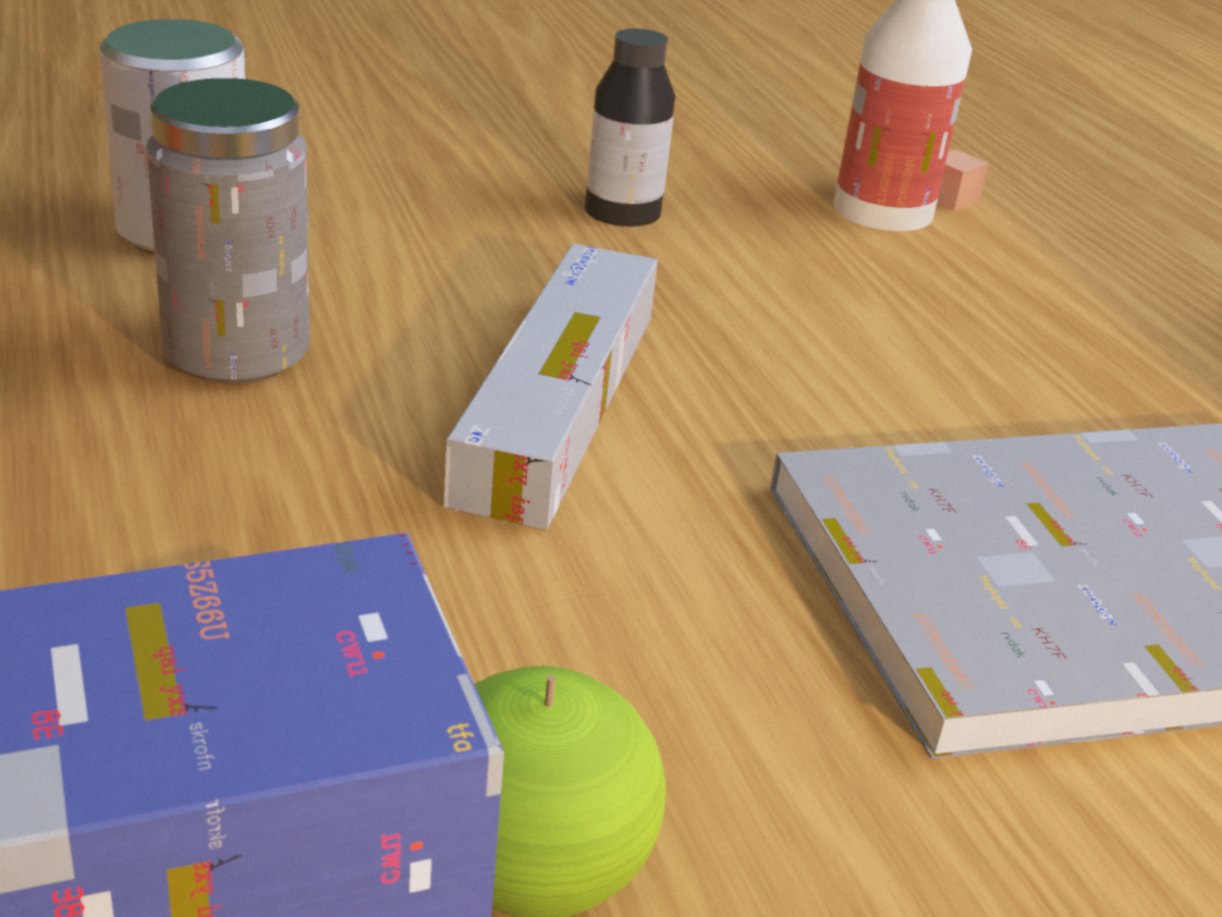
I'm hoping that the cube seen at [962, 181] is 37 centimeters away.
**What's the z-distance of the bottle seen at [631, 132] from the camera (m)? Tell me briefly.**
Roughly 0.863 m.

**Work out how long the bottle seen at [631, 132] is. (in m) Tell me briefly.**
Approximately 0.113 m.

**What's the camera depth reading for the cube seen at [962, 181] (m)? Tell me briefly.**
About 0.936 m.

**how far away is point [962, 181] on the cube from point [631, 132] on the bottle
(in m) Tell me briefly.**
roughly 0.223 m

